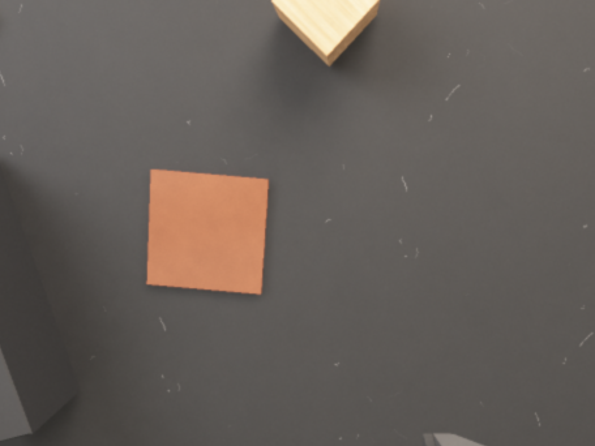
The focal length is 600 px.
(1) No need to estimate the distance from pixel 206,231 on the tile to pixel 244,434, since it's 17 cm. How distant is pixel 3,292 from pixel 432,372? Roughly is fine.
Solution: It comes to 32 cm.
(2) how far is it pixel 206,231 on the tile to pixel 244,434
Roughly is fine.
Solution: You said it's 17 cm.
